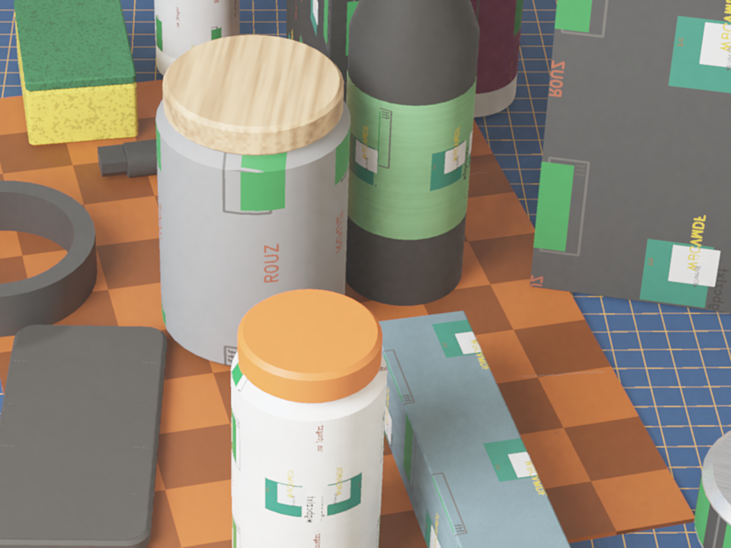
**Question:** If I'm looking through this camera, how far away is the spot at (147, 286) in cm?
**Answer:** About 107.1 cm

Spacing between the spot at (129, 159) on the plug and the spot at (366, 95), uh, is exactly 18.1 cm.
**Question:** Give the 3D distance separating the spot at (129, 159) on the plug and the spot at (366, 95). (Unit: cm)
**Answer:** 18.1 cm

